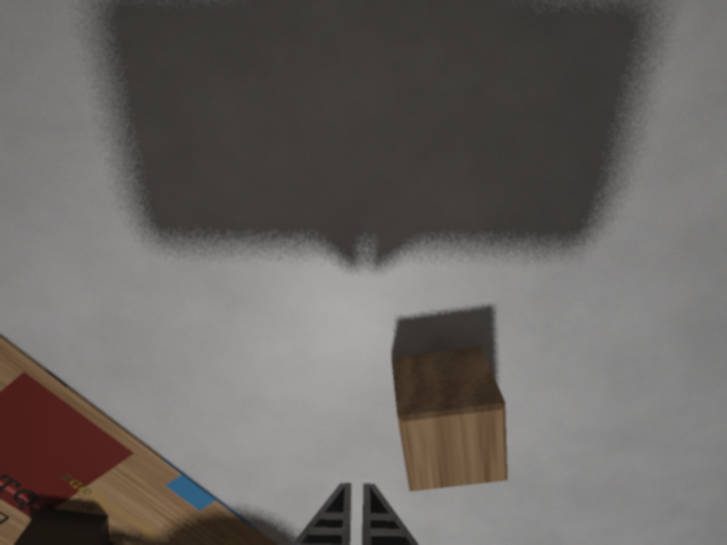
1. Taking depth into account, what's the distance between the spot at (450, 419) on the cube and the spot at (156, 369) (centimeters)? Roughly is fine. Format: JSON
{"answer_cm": 12}
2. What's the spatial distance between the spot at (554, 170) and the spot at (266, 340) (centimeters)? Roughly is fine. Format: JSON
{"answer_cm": 12}
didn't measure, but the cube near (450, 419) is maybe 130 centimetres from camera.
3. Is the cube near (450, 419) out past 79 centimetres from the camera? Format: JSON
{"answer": false}
